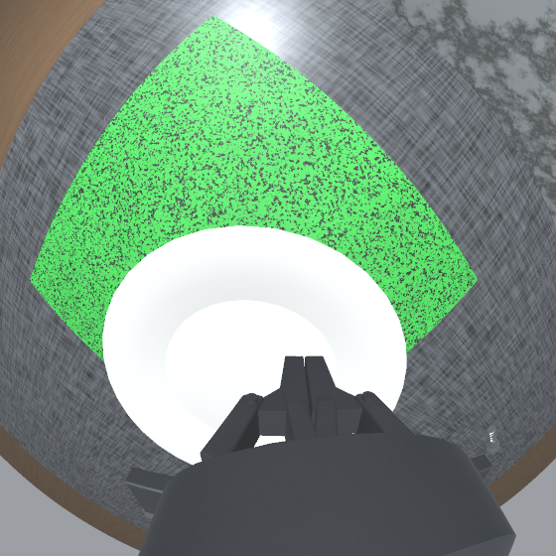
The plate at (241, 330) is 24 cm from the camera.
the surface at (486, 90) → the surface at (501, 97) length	3.7 cm
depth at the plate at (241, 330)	24 cm
